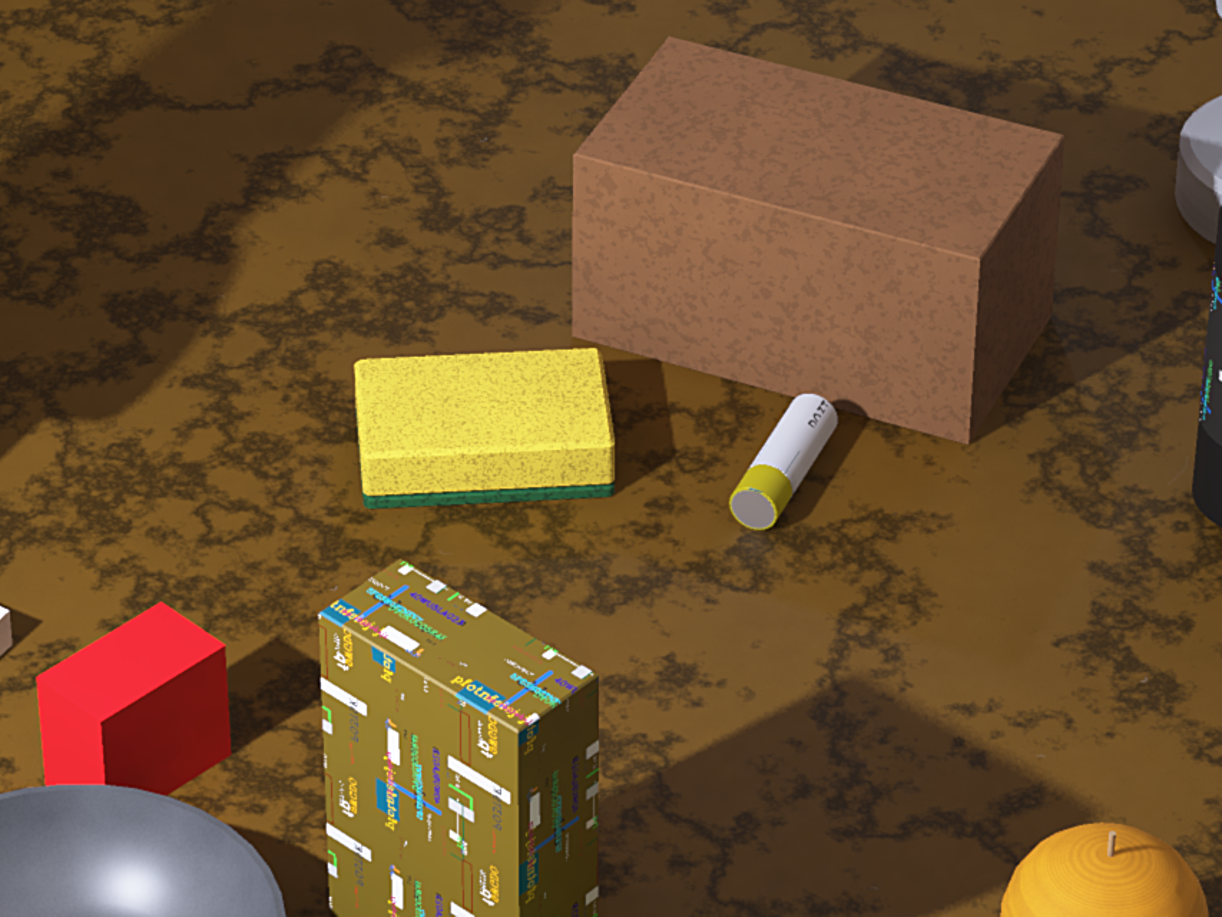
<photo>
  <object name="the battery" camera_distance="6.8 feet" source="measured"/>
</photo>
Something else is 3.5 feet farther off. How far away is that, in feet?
That comes to 10.3 feet.
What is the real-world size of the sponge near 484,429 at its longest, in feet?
0.3 feet end to end.
